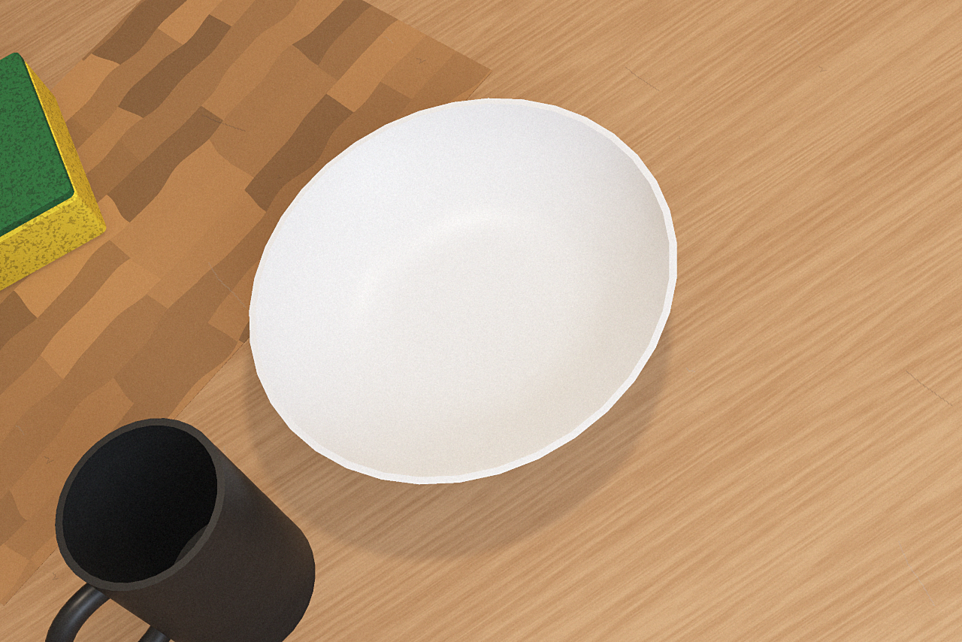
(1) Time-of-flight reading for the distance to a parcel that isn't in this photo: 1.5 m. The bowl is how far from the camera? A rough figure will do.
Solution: 0.64 m, roughly.
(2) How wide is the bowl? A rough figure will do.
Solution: I'd estimate 0.18 m.
